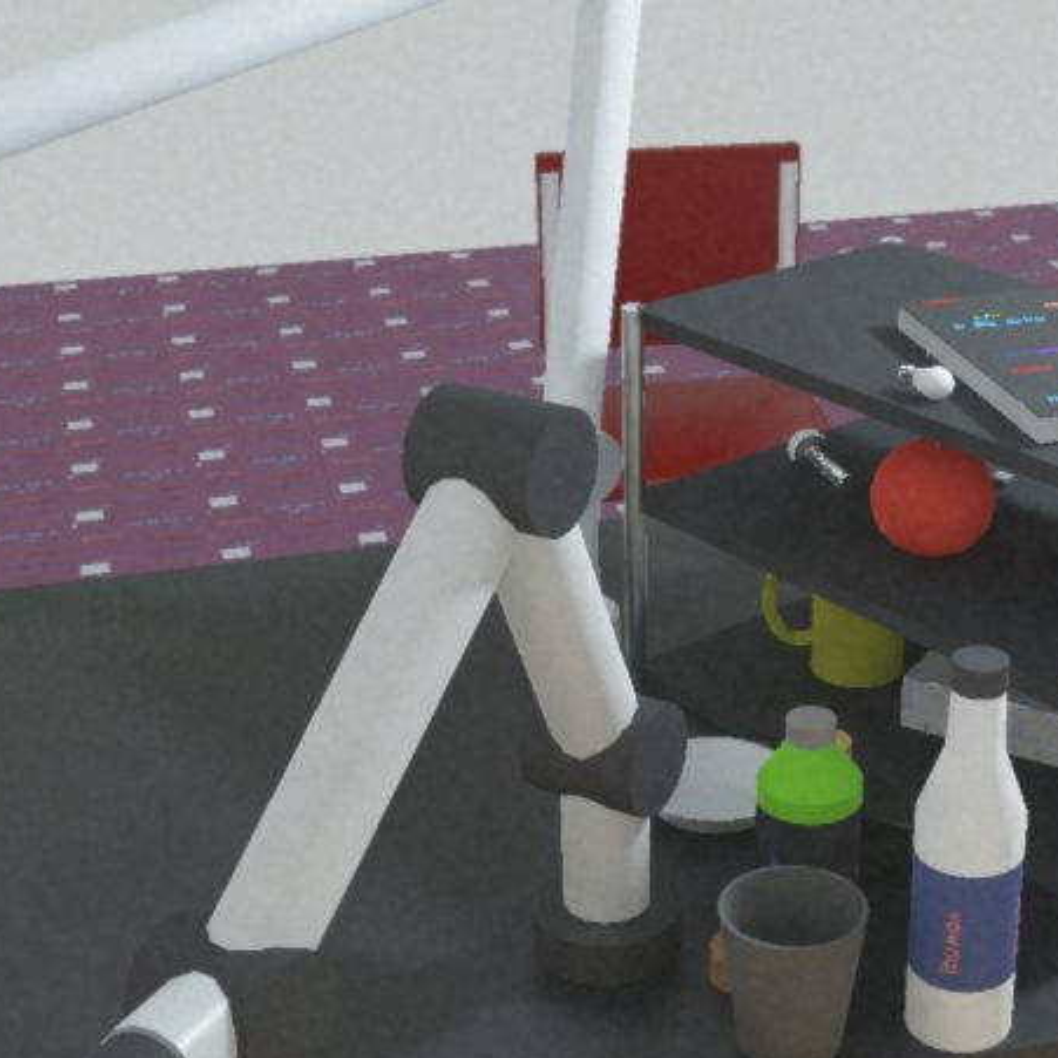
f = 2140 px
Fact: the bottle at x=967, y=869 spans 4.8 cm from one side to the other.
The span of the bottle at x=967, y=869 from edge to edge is 4.8 cm.
